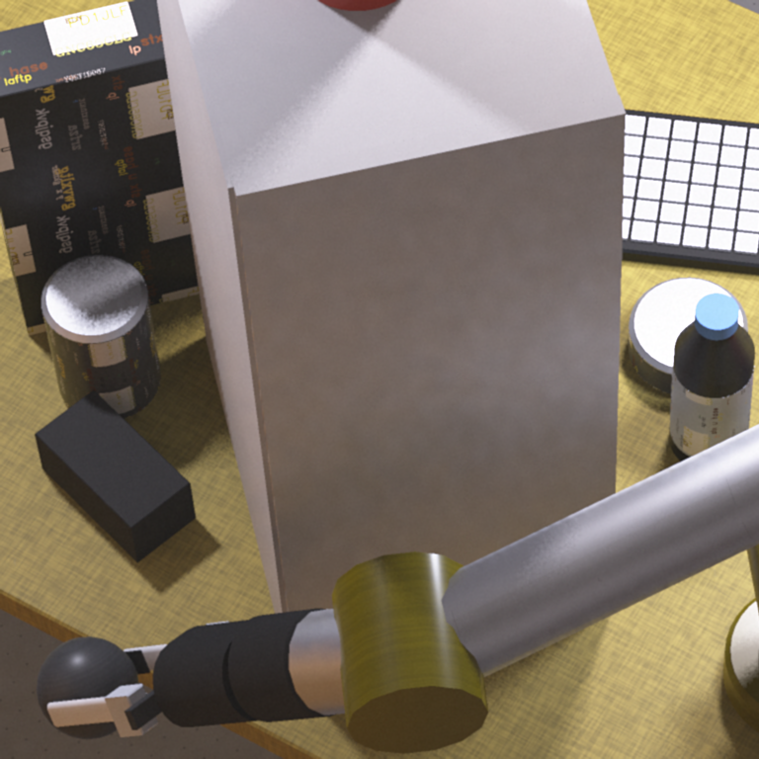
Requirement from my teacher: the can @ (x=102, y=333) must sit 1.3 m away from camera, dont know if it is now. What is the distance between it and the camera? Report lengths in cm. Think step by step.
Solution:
True size ≈ 7.3 cm
Opposite edges: (50, 346), (153, 329)
Size in pixels = √((153 - 50)² + (346 - 329)²) = 104 px
Focal length ≈ 3680 px
Depth = focal length × true size / size in pixels = 3680 × 7.3 / 104 = 258.3 cm
